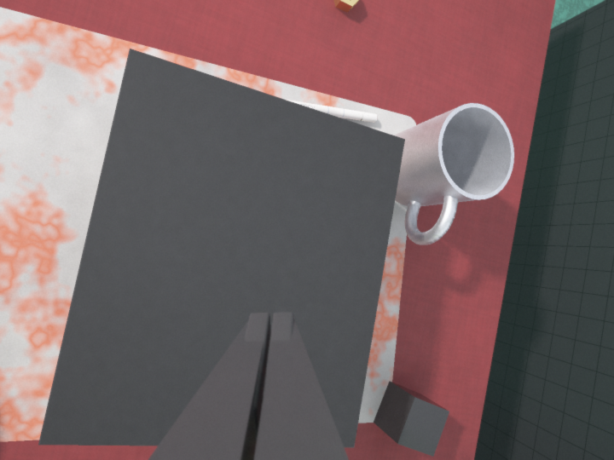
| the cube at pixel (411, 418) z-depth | 304 millimeters. |
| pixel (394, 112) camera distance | 346 millimeters. |
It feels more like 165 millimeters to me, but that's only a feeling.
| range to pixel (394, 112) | 346 millimeters. |
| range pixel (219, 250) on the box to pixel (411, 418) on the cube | 211 millimeters. |
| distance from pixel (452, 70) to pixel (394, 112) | 80 millimeters. |
